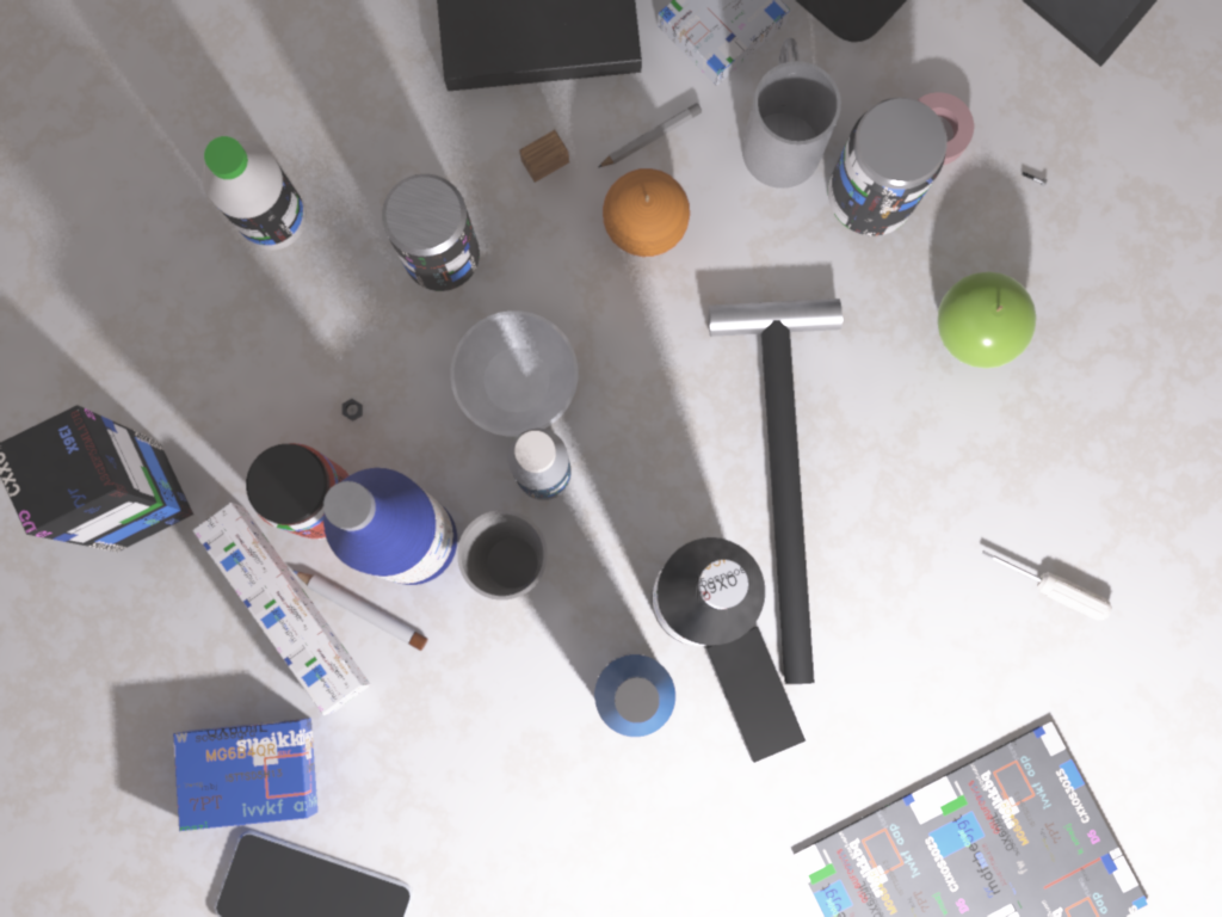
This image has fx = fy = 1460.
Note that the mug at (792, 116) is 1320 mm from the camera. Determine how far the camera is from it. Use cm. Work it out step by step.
Distance from the camera = 132.0 cm (as stated)
No estimate is needed, so the answer is 132.0 cm.
